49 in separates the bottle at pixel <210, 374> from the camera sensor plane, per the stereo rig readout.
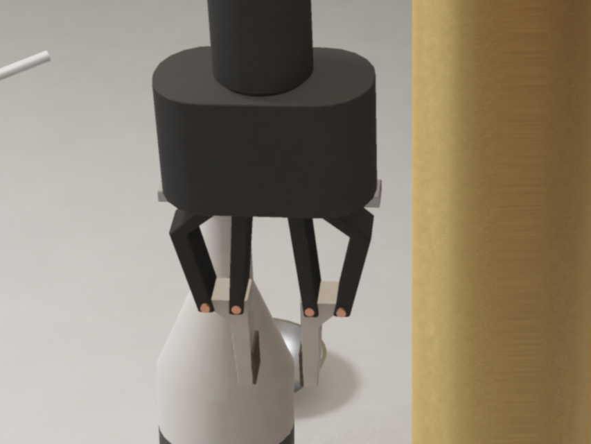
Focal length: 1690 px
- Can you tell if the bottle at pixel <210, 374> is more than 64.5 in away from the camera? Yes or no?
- No
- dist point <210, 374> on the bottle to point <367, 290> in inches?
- I get 28.6 in.
